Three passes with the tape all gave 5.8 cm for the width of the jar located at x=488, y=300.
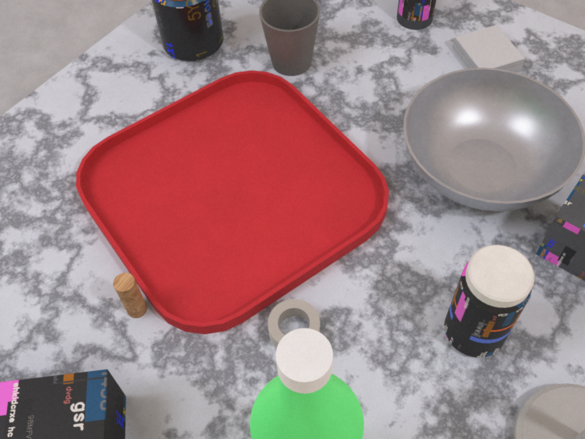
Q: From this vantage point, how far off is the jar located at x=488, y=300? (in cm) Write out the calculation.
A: Real size: about 5.8 cm, as given
Edges: (457, 285), (518, 316)
Apparent size = sqrt((518 - 457)^2 + (316 - 285)^2) = 68 px
Focal length: about 670 px
Distance from the camera = focal length * real size / apparent size = 670 * 5.8 / 68 = 57.1 cm
